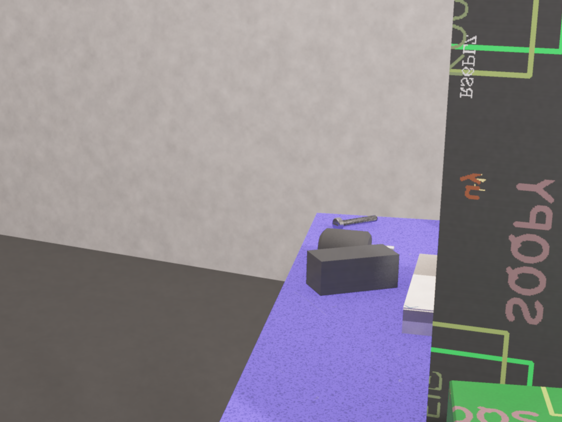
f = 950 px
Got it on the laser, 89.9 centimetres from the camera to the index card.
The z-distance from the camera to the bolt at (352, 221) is 83.1 centimetres.
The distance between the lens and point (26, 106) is 376.2 centimetres.
